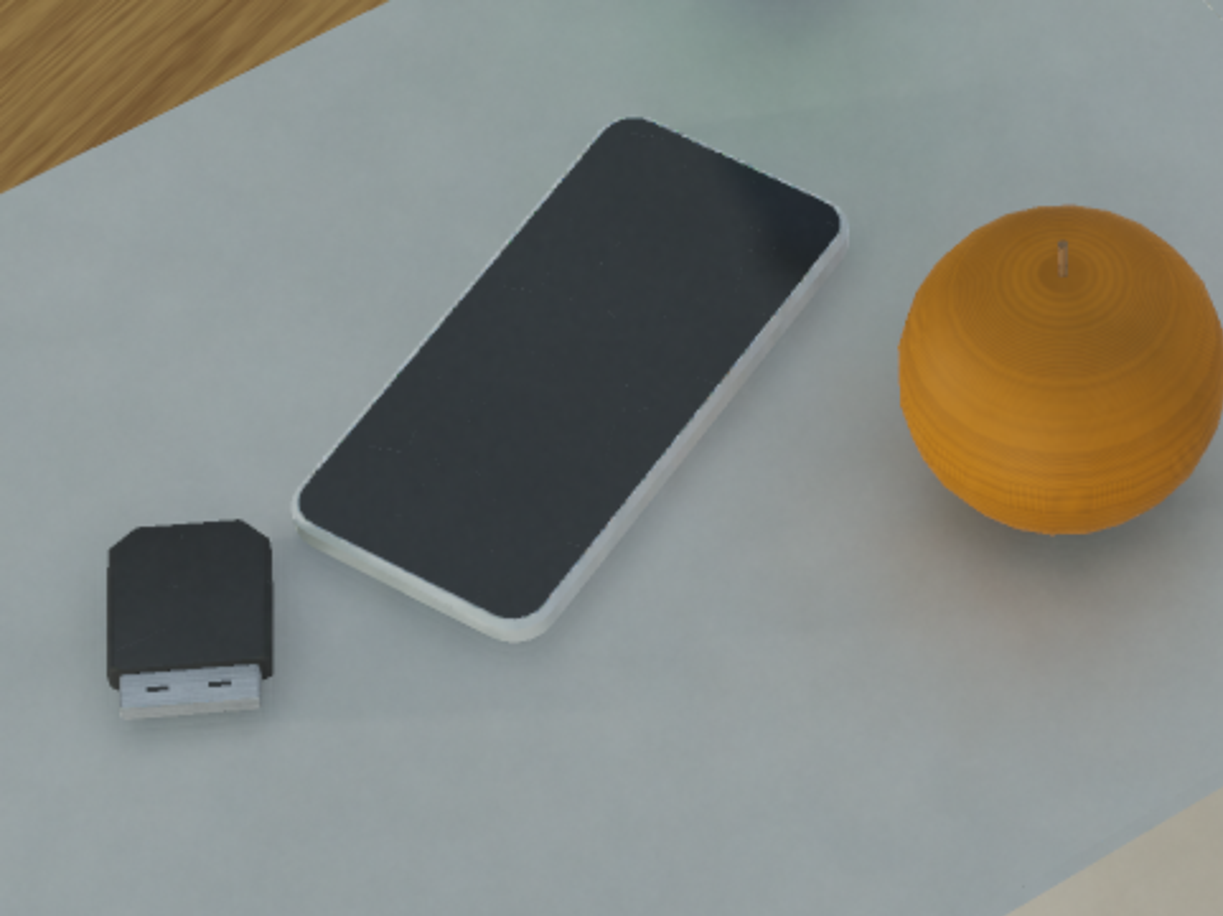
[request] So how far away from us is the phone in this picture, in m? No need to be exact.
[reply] Roughly 1.18 m.
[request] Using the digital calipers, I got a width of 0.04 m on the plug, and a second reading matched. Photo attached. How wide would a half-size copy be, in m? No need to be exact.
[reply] That would be 0.02 m.
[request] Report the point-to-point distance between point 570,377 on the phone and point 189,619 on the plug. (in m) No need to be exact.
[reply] I get 0.12 m.
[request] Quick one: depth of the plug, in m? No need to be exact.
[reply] The depth is 1.21 m.
